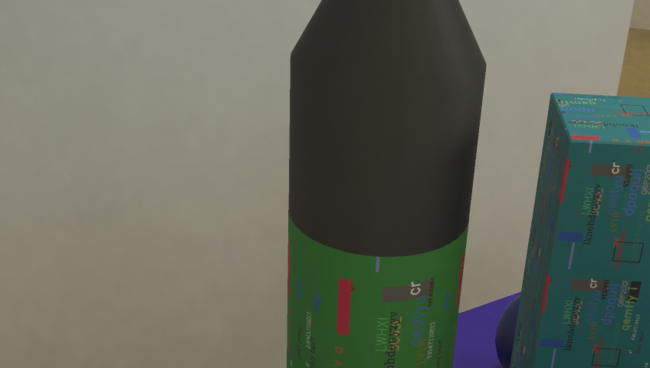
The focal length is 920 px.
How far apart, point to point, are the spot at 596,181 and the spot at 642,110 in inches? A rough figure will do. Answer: approx. 2 in
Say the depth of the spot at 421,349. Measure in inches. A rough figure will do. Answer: approx. 17 in
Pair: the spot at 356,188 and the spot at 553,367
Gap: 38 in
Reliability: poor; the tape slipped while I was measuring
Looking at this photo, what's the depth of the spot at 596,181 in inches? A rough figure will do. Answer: approx. 15 in
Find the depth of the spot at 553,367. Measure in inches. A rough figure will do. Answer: approx. 17 in
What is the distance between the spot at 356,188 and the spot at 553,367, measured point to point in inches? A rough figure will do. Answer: approx. 5 in
